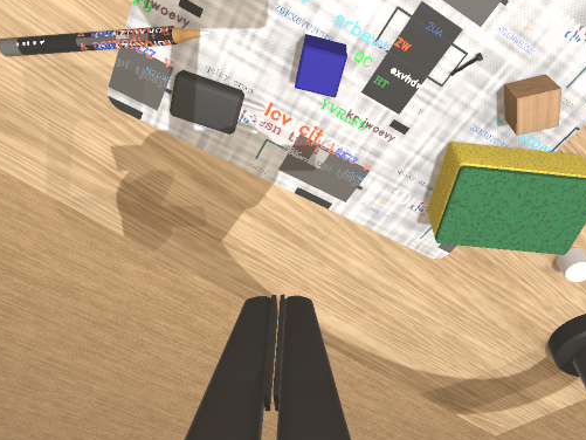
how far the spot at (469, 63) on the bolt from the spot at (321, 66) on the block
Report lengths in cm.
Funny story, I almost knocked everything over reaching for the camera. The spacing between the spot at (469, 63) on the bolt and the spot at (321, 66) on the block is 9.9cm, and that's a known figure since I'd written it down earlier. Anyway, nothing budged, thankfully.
9.9cm.
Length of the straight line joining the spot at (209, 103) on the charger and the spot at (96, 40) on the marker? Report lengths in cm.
7.6cm.
